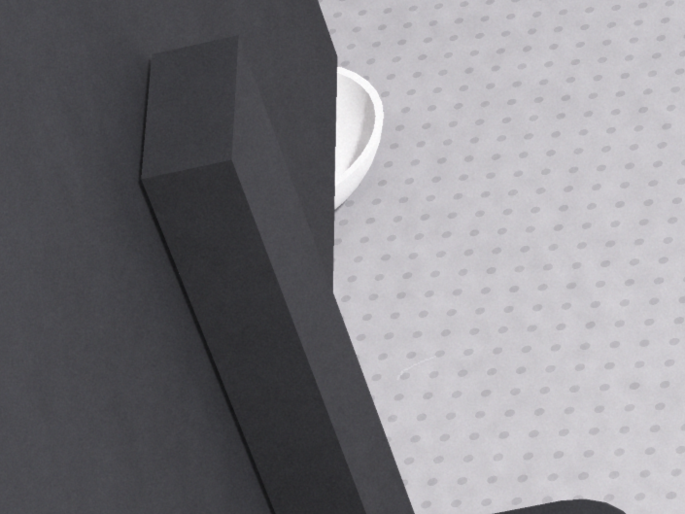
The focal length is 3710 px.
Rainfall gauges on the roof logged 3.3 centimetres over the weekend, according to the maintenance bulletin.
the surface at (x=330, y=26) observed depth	150 centimetres.
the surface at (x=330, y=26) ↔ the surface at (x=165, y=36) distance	45 centimetres.
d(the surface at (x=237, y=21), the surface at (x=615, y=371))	22 centimetres.
